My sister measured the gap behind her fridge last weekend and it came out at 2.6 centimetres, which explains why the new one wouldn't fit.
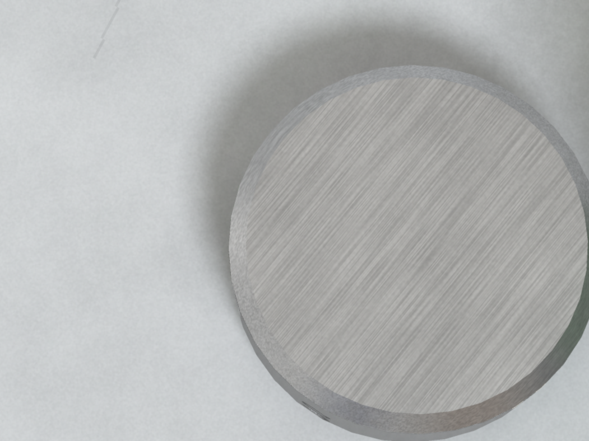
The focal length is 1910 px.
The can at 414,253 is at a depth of 42.7 centimetres.
